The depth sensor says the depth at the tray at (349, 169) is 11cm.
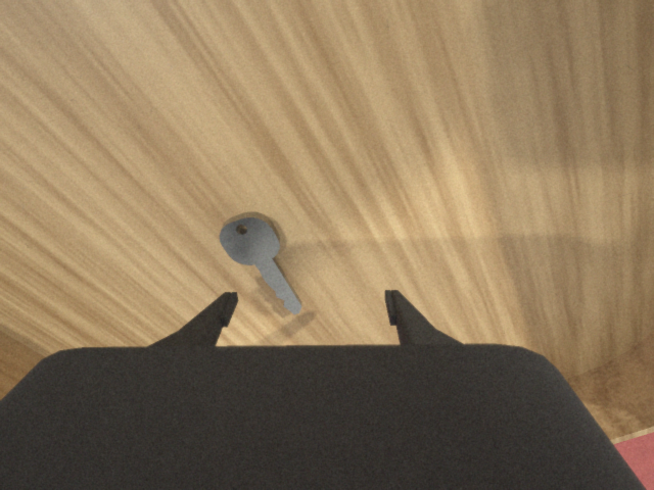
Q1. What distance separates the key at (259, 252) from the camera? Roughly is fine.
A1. That's 12cm.

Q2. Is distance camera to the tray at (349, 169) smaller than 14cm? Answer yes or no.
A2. Yes.

